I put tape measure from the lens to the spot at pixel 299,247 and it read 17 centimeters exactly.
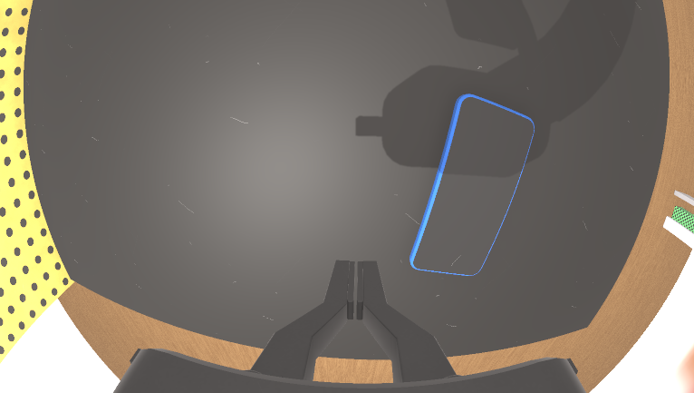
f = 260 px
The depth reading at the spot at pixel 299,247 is 17 centimeters.
